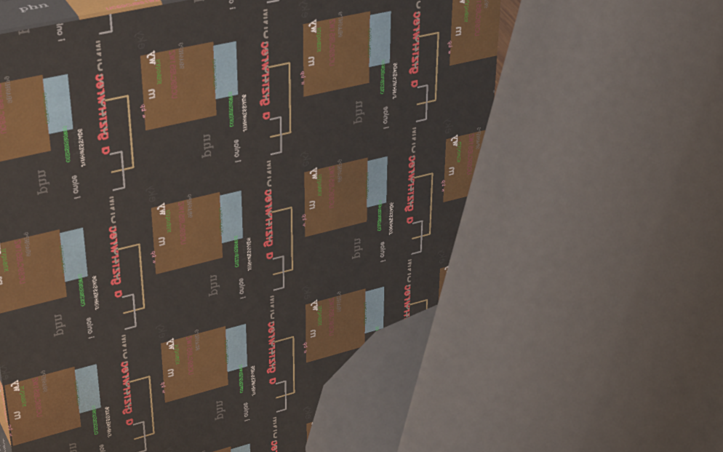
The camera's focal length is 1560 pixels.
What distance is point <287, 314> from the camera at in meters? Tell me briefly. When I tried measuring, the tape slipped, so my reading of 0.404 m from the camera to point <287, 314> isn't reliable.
Depth: 0.544 m.
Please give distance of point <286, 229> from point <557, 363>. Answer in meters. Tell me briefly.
Somewhere around 0.204 m.
